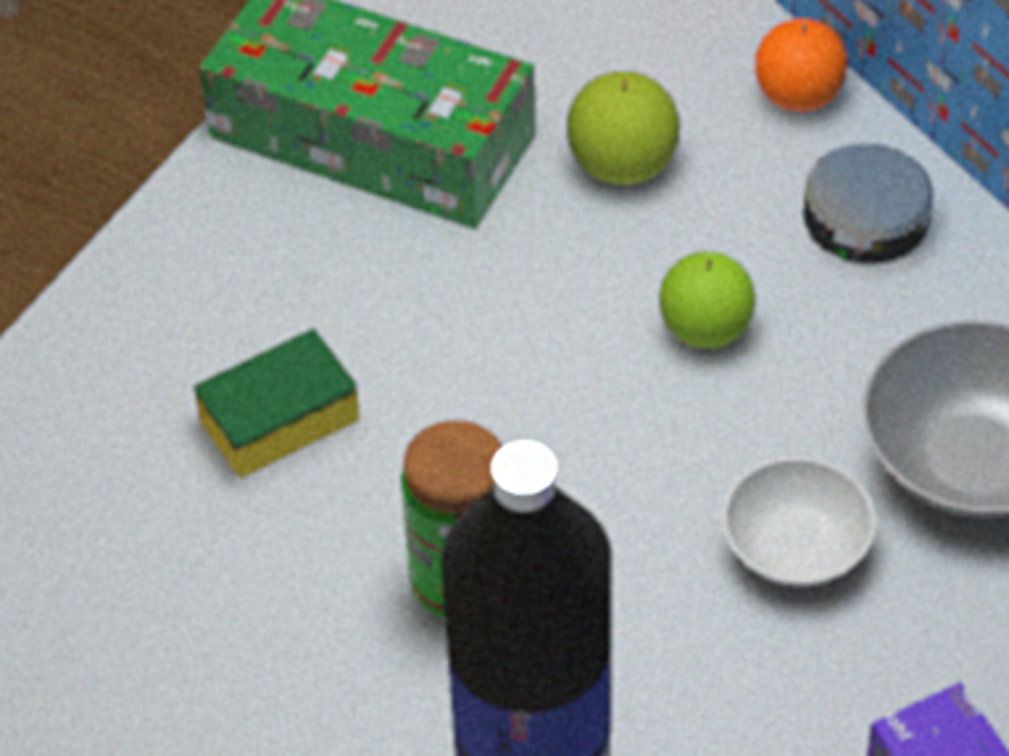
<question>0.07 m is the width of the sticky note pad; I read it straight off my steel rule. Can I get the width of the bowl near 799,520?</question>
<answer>0.09 m wide.</answer>
